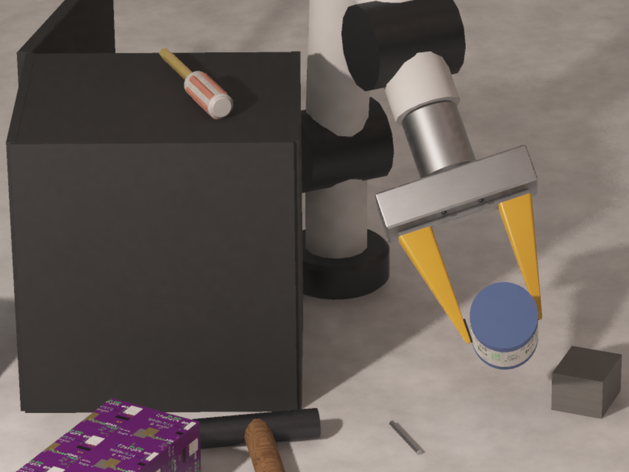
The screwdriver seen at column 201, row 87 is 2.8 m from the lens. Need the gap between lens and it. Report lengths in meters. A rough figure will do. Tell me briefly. The screwdriver seen at column 201, row 87 is at a depth of 2.8 m.
